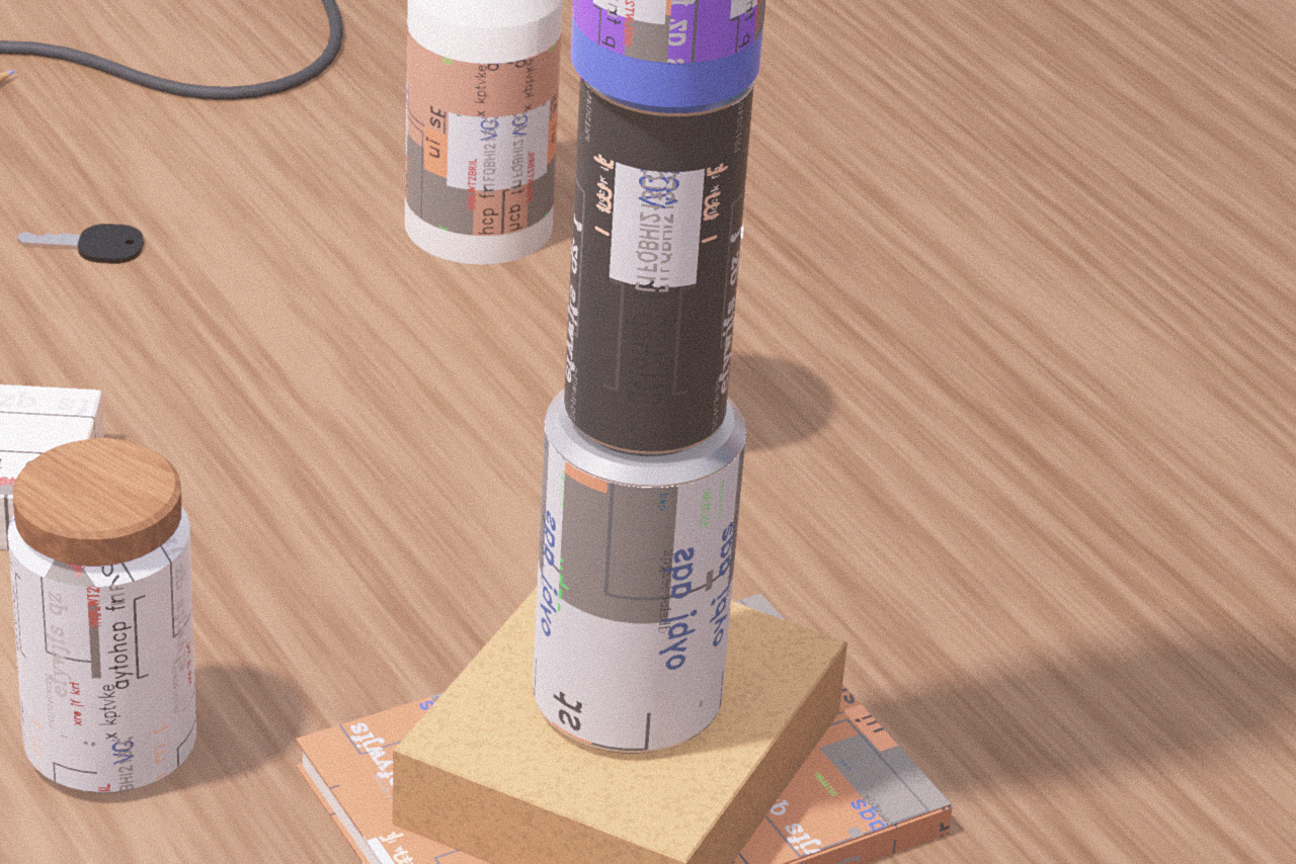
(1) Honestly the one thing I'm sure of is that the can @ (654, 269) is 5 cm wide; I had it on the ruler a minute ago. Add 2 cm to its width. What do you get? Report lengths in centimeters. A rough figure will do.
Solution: 7
